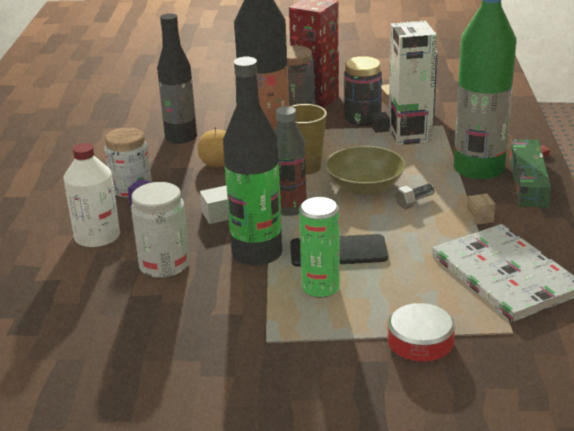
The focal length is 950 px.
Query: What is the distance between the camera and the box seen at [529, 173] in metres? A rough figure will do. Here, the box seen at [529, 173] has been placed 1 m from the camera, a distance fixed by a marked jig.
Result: That's 1 m.
